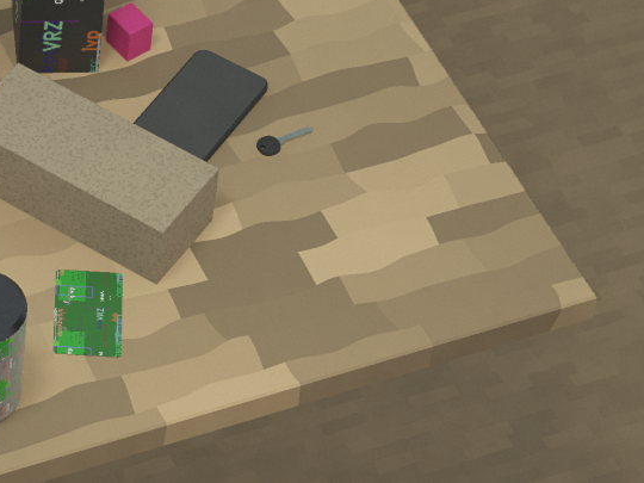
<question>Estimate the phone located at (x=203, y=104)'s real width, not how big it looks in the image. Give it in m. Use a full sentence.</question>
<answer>Measured across, the phone located at (x=203, y=104) comes to 0.07m.</answer>
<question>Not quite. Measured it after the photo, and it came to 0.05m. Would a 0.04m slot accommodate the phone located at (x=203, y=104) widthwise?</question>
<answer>No</answer>
